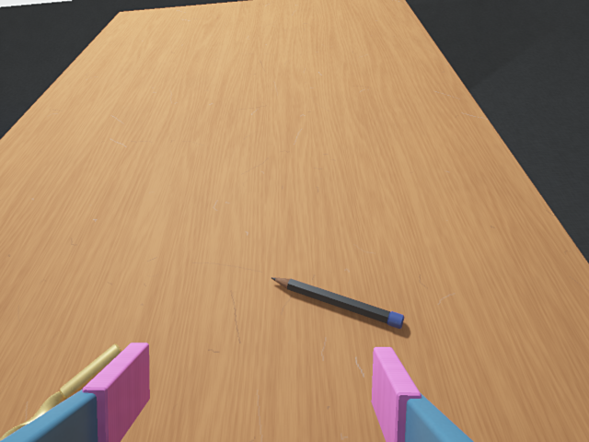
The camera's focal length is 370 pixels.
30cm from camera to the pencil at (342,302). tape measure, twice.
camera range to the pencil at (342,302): 30cm
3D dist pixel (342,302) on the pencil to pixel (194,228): 17cm
